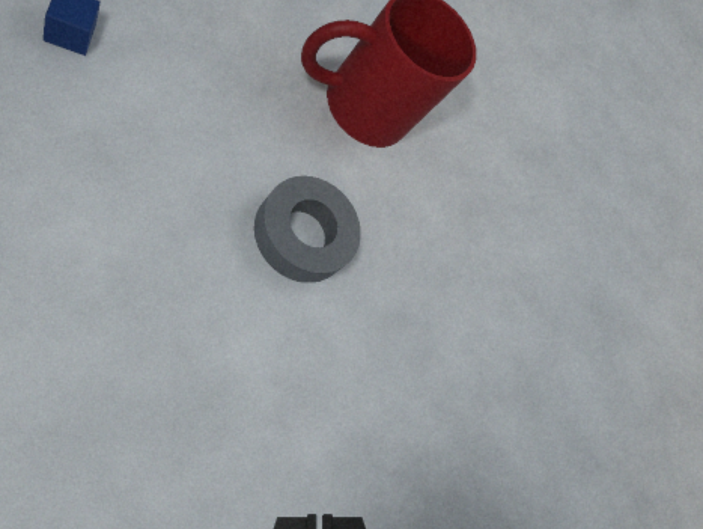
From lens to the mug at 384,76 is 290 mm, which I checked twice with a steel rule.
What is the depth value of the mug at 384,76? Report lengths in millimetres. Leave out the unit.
290
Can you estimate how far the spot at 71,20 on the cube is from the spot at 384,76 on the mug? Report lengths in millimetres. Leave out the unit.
133
